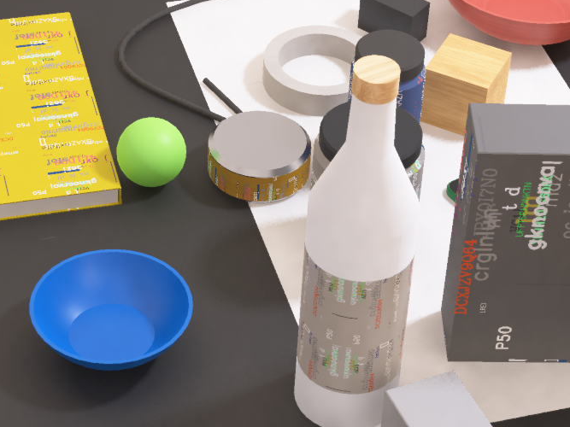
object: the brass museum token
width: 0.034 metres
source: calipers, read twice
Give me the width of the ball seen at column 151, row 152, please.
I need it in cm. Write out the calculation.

Depth ~ 156.8 cm
Edge pixels: (117, 152), (185, 152)
Span in the image = 185 - 117 = 68 px
Focal length ~ 1940 px
Physical span = depth * span in the image / focal length = 156.8 * 68 / 1940 = 5.5 cm
